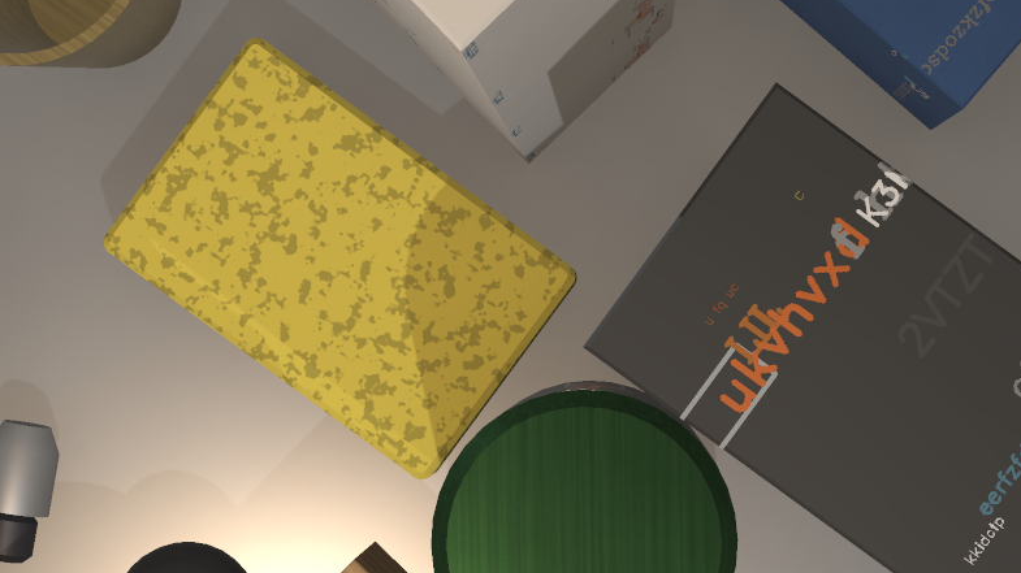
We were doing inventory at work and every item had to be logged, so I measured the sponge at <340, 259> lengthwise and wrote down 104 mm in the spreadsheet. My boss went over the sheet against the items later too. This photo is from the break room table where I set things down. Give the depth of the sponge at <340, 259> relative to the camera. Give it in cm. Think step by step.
Actual span: about 10.4 cm (from the question)
Endpoints: (175, 138), (504, 380)
Span in the image = sqrt((504 - 175)^2 + (380 - 138)^2) = 408 px
Focal length: about 2500 px
Distance = focal length * actual span / span in the image = 2500 * 10.4 / 408 = 63.7 cm
